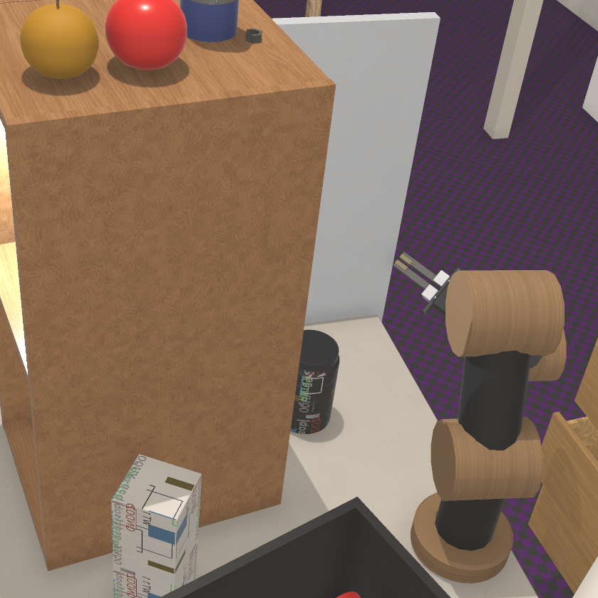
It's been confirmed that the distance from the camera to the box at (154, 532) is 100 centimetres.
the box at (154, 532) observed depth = 100 centimetres
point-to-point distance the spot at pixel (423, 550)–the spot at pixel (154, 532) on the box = 34.3 centimetres
